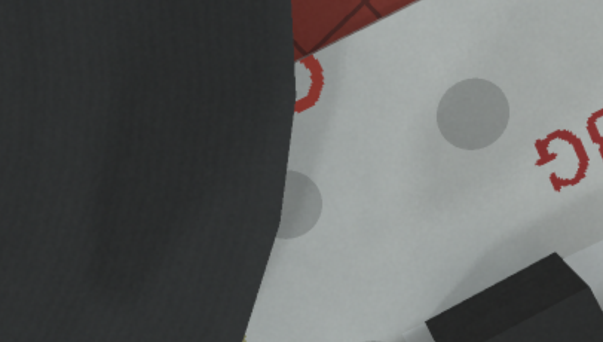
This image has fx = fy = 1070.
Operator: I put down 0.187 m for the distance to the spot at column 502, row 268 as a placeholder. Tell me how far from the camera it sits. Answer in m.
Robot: About 0.21 m.
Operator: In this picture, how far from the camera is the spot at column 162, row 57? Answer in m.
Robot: About 0.18 m.
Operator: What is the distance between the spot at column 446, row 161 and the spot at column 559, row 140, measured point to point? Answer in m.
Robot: About 0.021 m.
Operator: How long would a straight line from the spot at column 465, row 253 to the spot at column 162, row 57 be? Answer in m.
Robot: About 0.071 m.
